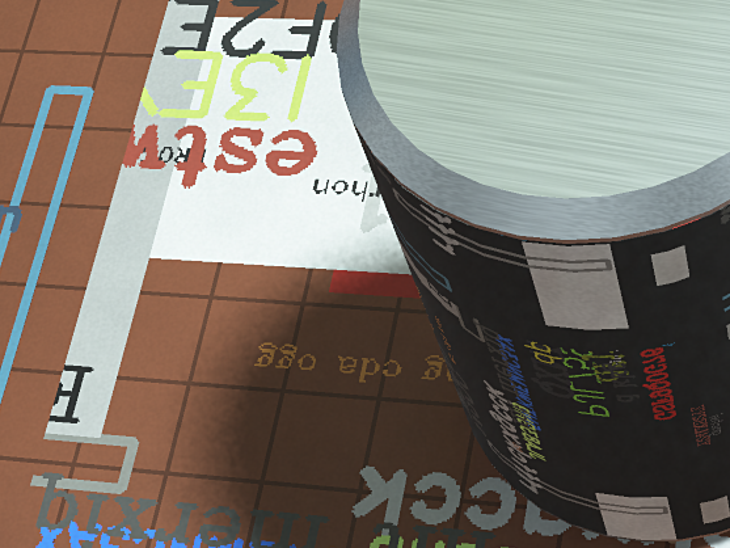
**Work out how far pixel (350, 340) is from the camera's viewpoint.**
40.9 cm

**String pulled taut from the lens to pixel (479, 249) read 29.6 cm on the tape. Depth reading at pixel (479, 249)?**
29.6 cm

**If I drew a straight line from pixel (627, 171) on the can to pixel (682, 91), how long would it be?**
1.4 cm

